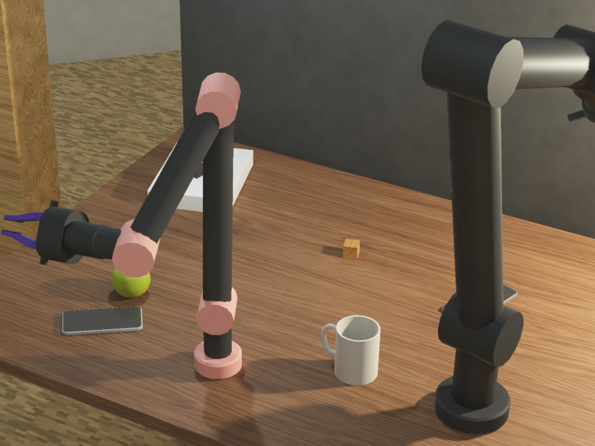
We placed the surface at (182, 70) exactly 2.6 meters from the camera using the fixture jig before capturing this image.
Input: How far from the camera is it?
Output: 2.6 meters
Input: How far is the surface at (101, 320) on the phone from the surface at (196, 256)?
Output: 0.24 meters
